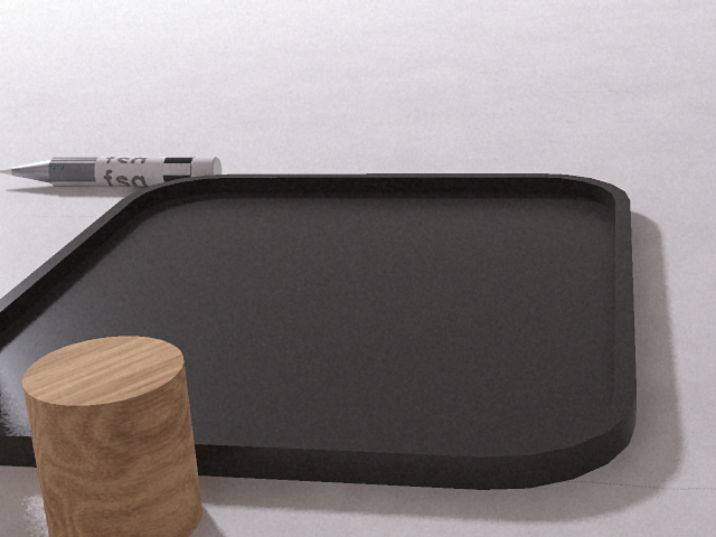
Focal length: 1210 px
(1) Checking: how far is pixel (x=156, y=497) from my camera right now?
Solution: Pixel (x=156, y=497) sits about 362 millimeters away.
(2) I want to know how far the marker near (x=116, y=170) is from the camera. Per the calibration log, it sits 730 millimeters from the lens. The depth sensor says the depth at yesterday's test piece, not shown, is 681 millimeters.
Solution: The answer is 730 millimeters.
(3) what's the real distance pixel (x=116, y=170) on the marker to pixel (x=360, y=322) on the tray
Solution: Straight line: 273 millimeters.
